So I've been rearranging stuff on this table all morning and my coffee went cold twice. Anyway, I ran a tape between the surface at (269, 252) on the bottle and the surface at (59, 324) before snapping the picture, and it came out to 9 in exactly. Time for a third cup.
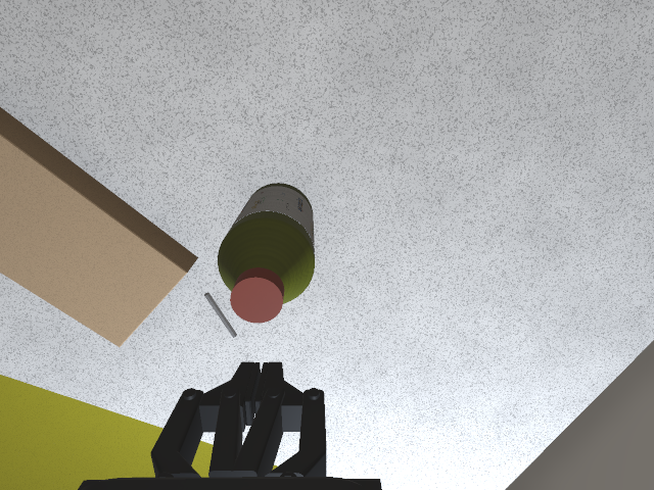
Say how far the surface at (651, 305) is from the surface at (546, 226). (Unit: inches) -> 5
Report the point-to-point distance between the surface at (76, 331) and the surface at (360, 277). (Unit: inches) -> 9
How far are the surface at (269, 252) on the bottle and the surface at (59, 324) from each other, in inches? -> 9
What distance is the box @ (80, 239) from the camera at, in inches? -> 9
